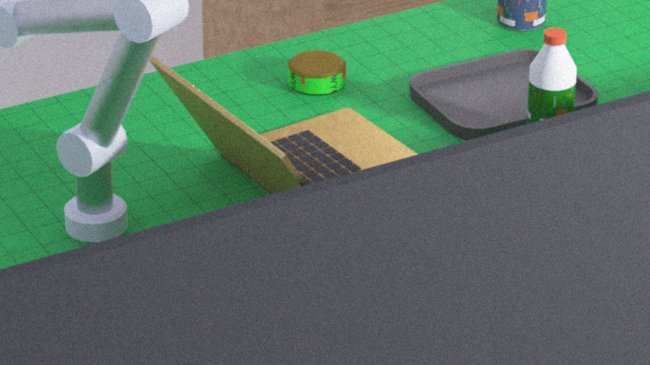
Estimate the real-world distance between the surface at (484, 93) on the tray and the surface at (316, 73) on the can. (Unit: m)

0.24 m

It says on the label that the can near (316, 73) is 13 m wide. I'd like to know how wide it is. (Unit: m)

About 0.08 m, going by the photo. Is 13 m a typo?

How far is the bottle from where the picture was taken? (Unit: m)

2.93 m

